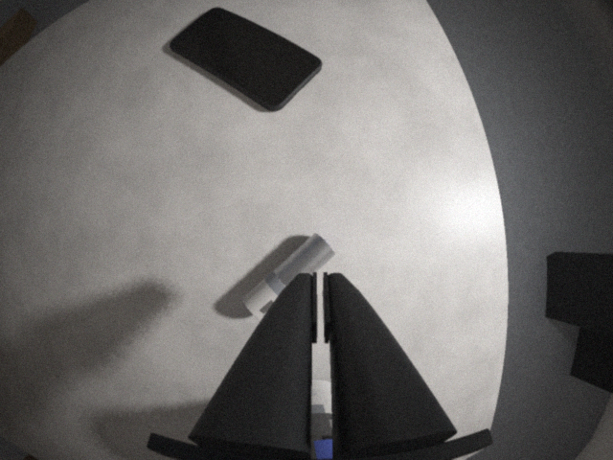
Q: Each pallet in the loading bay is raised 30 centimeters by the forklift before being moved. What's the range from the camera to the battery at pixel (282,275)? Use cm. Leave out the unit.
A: 16.9
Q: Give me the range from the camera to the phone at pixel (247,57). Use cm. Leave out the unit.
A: 18.2
